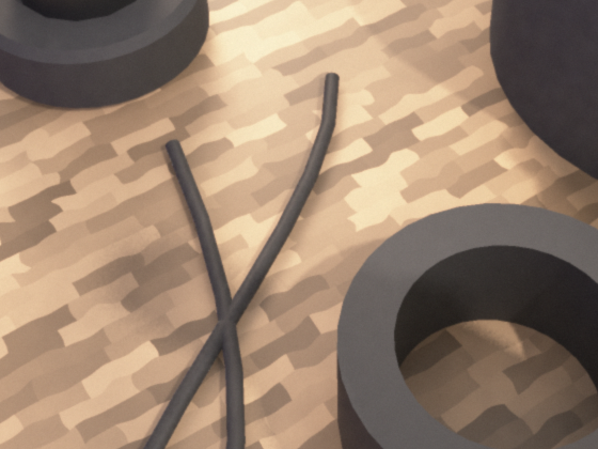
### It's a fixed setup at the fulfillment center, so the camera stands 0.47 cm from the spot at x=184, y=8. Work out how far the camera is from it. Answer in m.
It looks closer to 0.47 meters, so I'd double-check that 0.47 cm.

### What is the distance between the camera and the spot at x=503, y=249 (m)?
About 0.372 meters.

